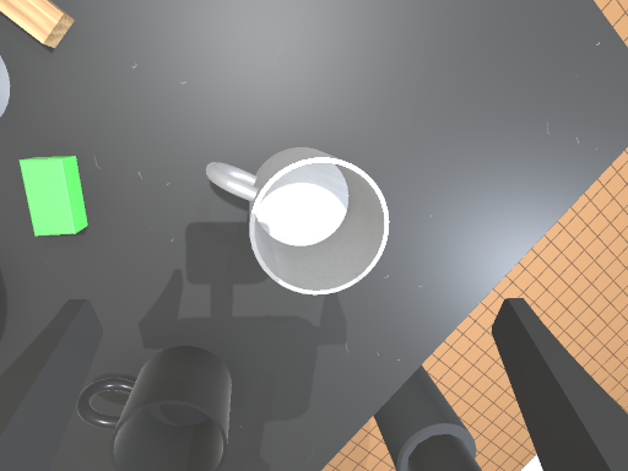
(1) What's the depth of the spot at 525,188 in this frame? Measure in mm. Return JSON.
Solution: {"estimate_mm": 400}
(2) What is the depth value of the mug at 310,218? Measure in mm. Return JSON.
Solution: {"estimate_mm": 372}
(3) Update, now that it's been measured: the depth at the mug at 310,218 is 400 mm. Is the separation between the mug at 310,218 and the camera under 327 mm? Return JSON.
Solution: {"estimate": false}
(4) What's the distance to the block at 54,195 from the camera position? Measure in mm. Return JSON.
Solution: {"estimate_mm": 337}
